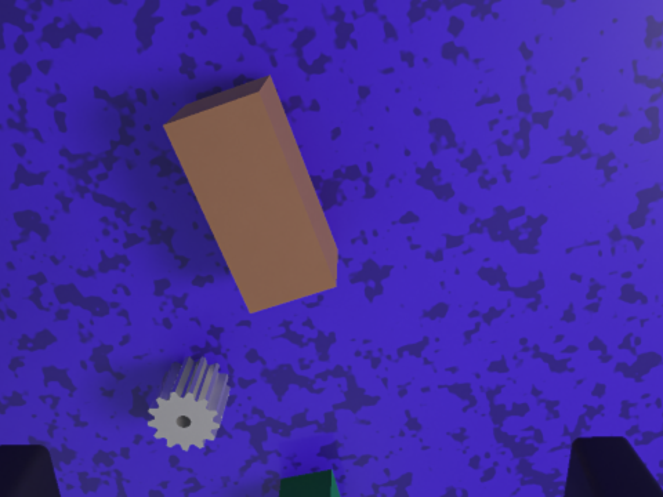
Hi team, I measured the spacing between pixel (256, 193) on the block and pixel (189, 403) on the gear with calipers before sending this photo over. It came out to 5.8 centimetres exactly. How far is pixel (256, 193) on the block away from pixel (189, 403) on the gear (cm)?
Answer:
5.8 centimetres
